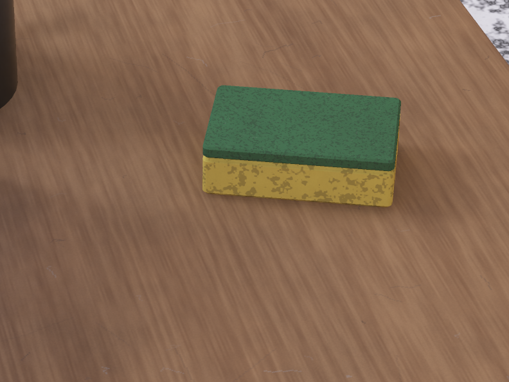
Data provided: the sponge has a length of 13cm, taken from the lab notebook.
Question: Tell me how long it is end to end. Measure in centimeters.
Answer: 13 centimetres.

